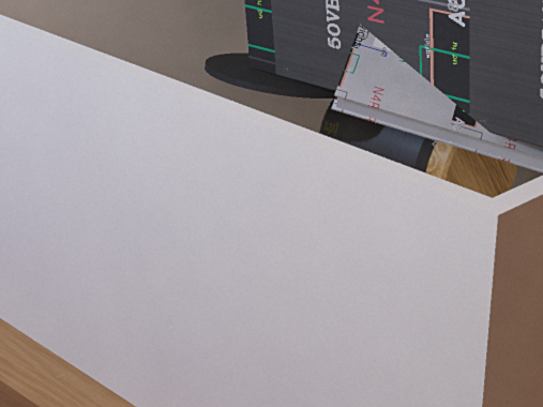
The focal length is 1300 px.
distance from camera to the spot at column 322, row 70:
0.749 m
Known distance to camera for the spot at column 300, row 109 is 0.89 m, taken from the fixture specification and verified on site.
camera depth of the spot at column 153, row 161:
0.535 m
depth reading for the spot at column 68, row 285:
0.616 m
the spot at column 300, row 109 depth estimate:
0.89 m
